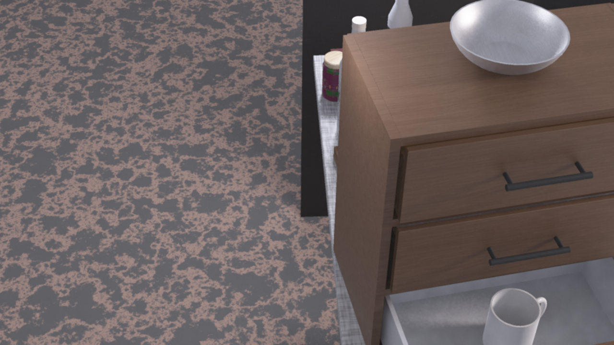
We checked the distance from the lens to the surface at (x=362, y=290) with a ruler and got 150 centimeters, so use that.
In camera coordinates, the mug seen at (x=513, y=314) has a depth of 153 centimeters.
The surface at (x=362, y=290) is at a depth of 150 centimeters.
